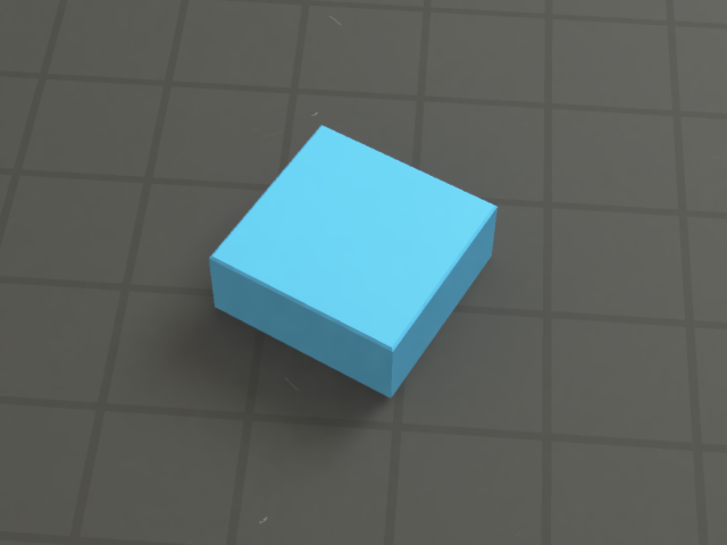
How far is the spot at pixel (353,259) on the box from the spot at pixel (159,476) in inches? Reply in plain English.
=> I'd say 3.4 inches.
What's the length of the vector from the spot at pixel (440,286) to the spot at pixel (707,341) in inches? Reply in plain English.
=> It's about 3.5 inches.
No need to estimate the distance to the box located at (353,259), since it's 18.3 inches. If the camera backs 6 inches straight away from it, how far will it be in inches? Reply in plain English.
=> Going by the figure you gave, it's 24.3 inches.
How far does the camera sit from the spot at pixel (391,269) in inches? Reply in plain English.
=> It's 18.2 inches away.
